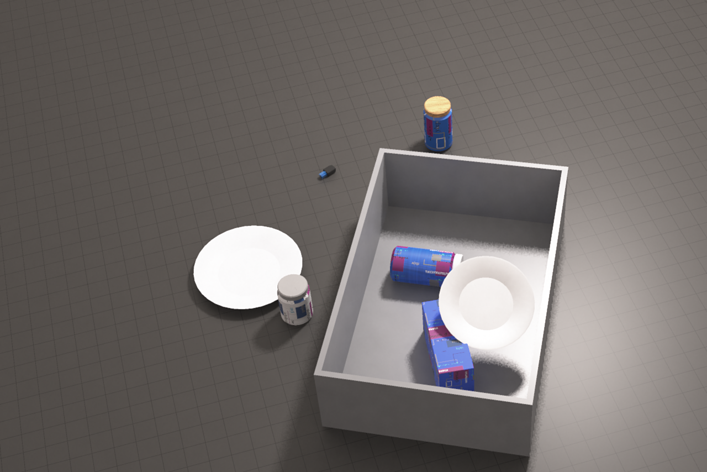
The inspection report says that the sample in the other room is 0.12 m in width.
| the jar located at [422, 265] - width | 0.07 m. |
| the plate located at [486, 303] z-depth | 2.46 m. |
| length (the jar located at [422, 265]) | 0.13 m. |
